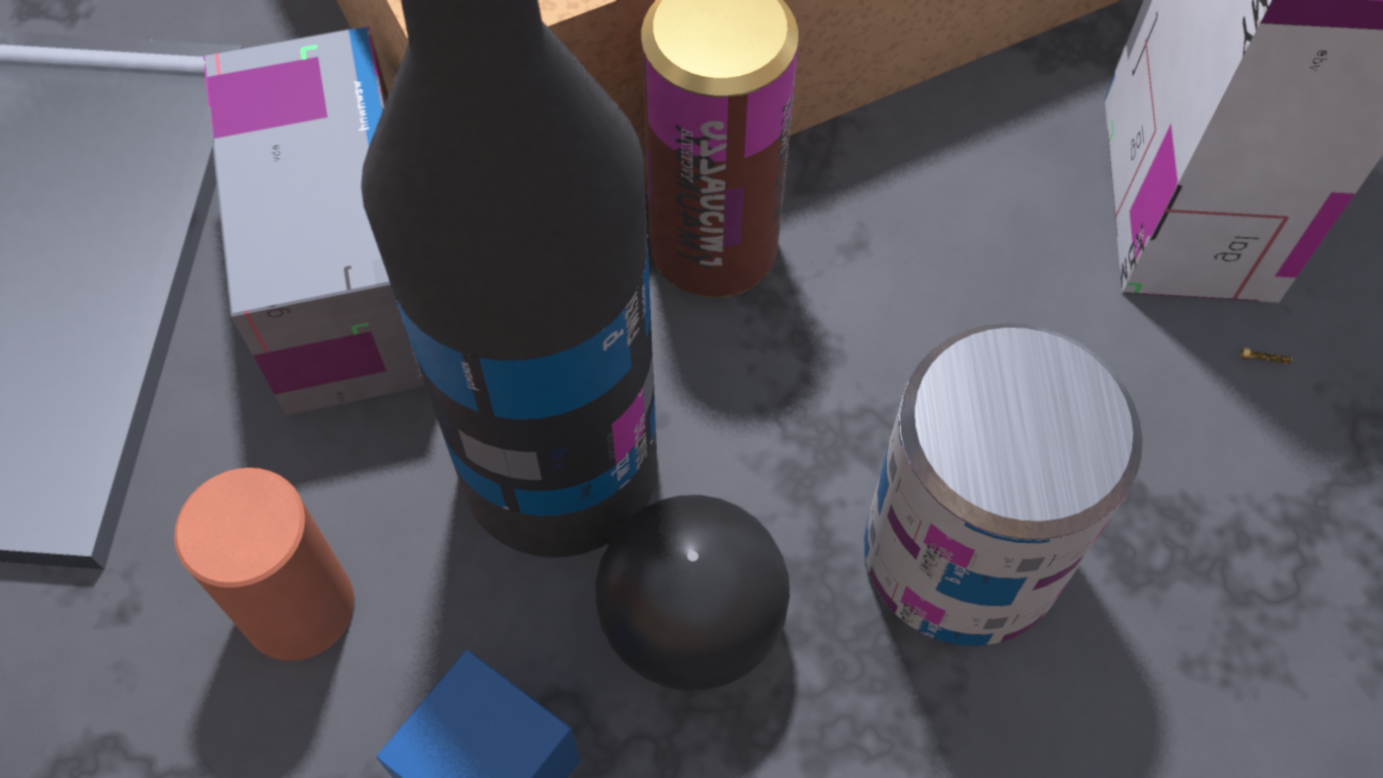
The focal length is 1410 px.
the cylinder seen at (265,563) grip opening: 4 cm
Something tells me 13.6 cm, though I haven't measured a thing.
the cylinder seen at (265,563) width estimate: 4 cm
